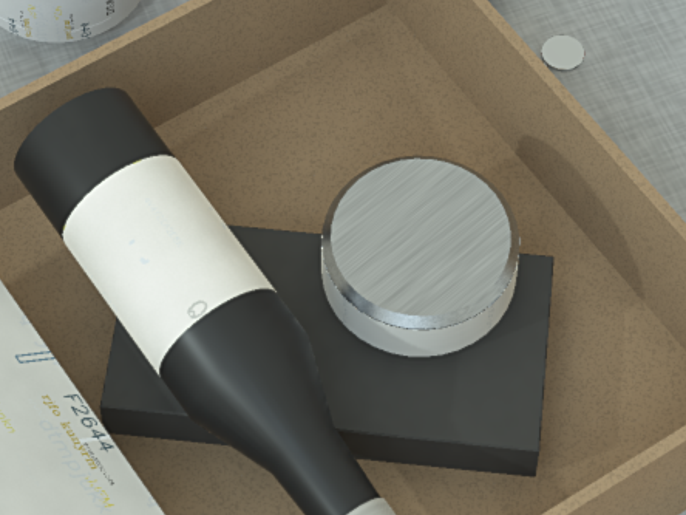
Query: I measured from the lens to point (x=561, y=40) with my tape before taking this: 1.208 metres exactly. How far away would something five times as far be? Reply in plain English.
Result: Going by the figure you gave, it's 6.04 metres.
